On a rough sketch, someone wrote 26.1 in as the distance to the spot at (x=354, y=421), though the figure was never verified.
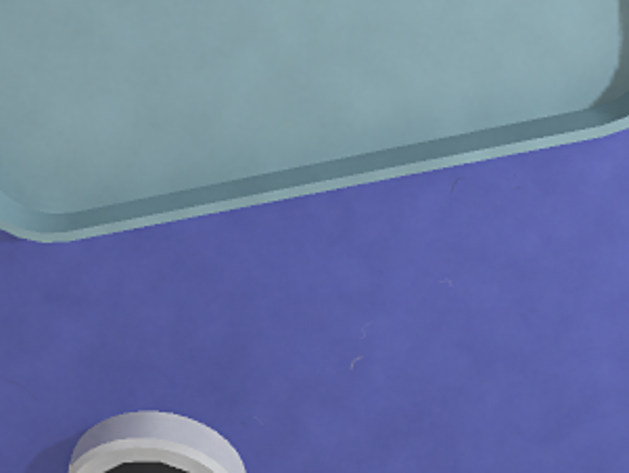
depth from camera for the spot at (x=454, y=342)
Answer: Estimated at 17.7 in.
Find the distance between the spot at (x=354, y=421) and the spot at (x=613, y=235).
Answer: ~5.9 in
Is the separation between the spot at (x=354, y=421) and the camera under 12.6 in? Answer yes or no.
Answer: No.
